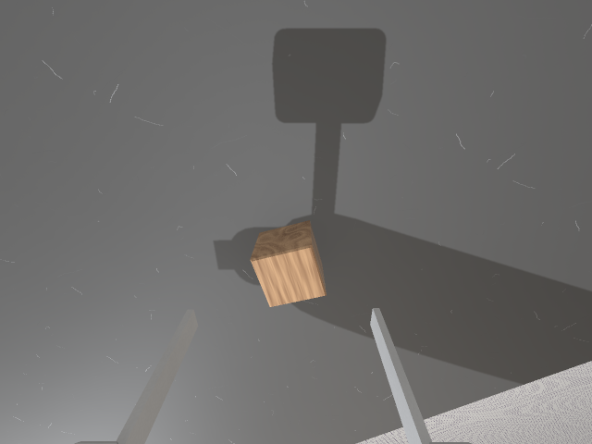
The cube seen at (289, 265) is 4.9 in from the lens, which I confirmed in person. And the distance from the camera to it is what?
4.9 in
